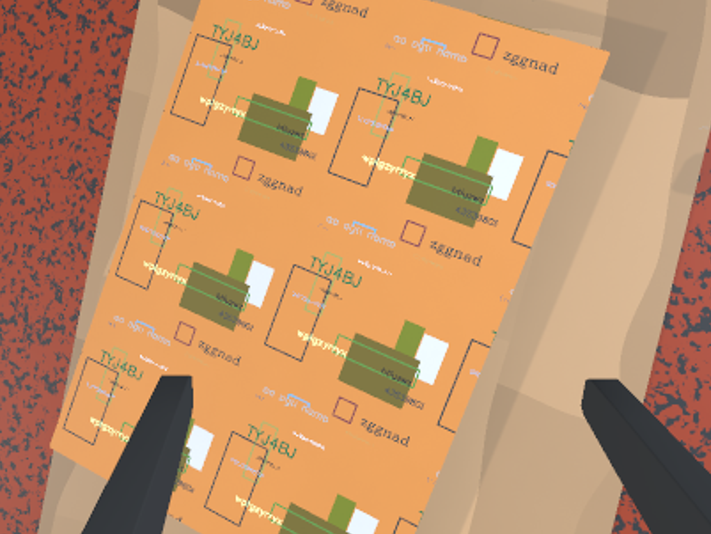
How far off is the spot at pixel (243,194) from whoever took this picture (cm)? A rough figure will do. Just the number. 23
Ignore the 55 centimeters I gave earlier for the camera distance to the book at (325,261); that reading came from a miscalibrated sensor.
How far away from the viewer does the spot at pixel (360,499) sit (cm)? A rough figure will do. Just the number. 23
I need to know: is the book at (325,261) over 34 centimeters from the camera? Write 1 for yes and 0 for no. 0
